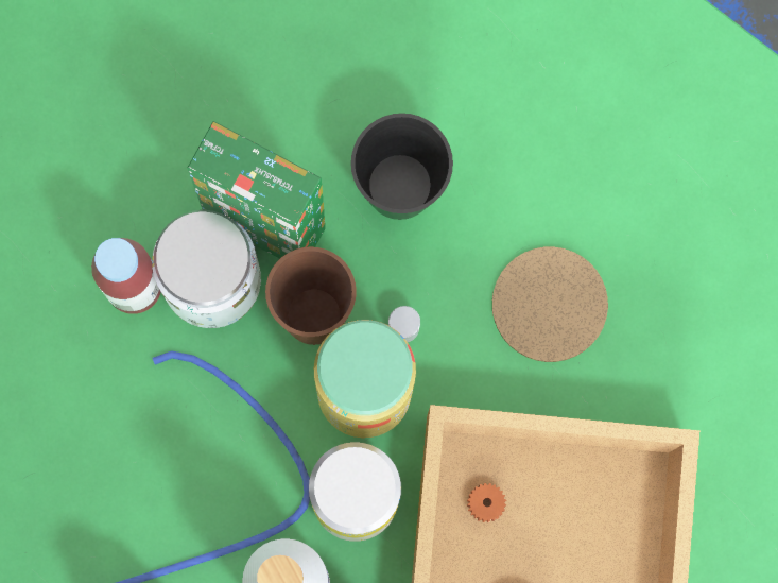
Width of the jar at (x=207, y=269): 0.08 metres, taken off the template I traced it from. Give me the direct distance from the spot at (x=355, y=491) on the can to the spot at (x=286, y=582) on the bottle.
0.14 metres
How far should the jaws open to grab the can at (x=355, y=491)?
0.07 metres
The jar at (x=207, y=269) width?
0.08 metres
